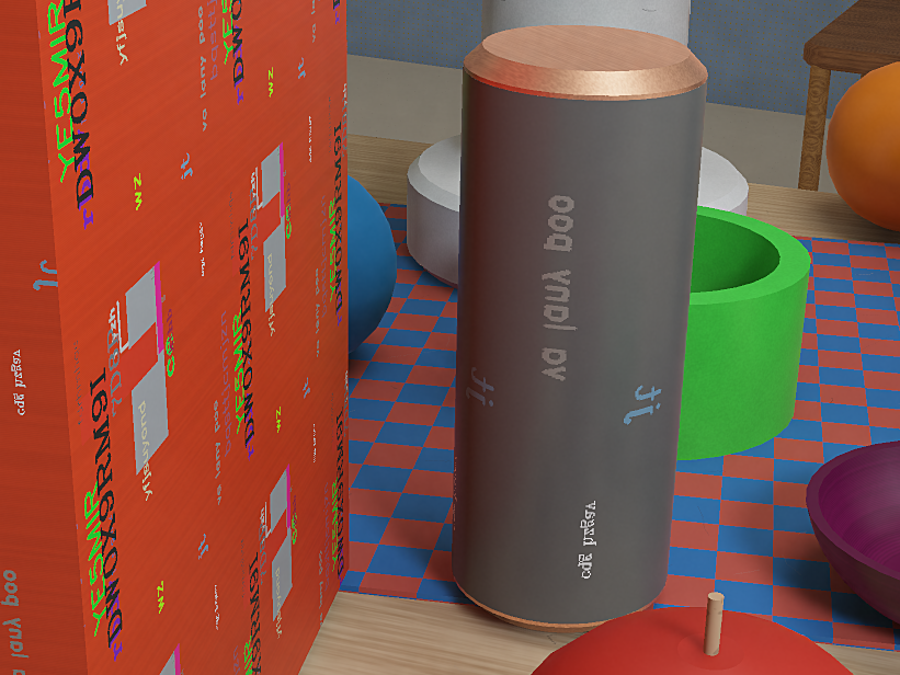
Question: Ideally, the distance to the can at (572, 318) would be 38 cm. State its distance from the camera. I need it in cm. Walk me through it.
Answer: Actual size ≈ 13.9 cm
Edge pixels: (542, 630), (588, 26)
Size in the image = √((588 - 542)² + (630 - 26)²) = 606 px
Focal length ≈ 1660 px
Depth = focal length × actual size / size in the image = 1660 × 13.9 / 606 = 38.1 cm
